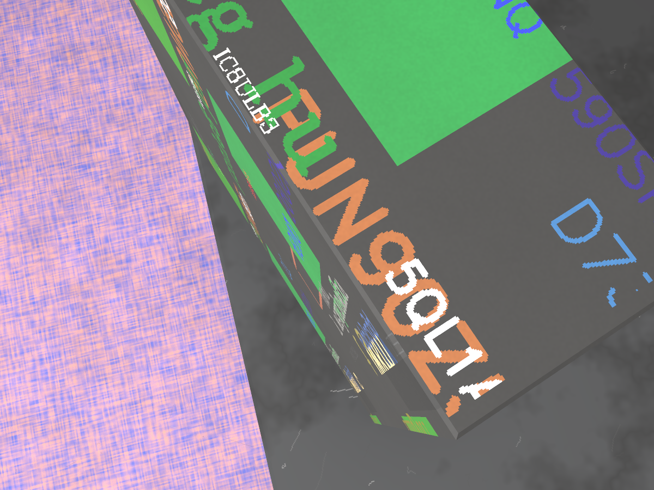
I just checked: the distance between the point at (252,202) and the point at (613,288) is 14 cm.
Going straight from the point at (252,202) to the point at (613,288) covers 14 cm.
